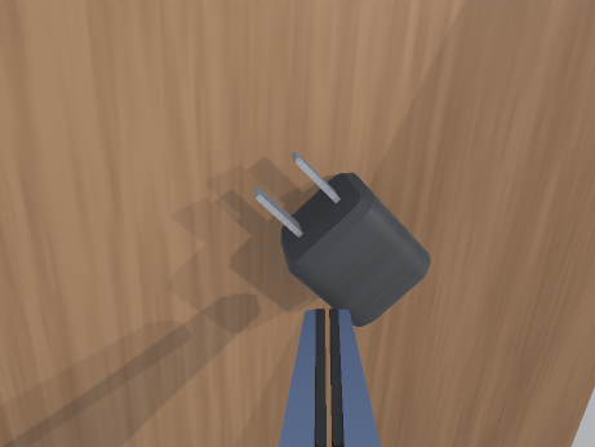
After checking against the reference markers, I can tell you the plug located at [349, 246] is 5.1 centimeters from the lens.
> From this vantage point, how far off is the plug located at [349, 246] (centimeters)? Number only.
5.1
